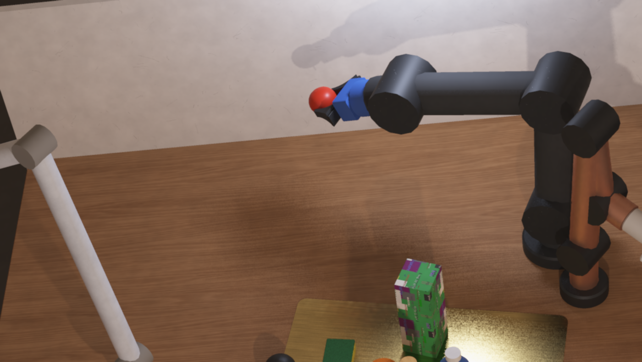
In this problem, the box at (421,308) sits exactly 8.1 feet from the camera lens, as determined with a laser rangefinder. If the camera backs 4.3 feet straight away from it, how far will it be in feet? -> 12.4 feet
